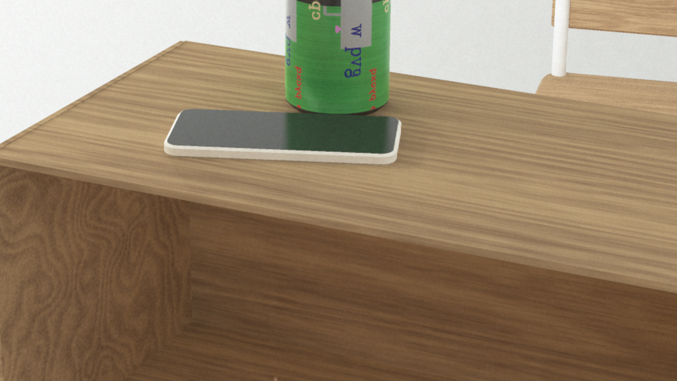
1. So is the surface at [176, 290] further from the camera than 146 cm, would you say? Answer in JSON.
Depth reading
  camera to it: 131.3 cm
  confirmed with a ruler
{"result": false}
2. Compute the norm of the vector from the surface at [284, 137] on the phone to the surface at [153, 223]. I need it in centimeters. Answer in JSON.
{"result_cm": 21.8}
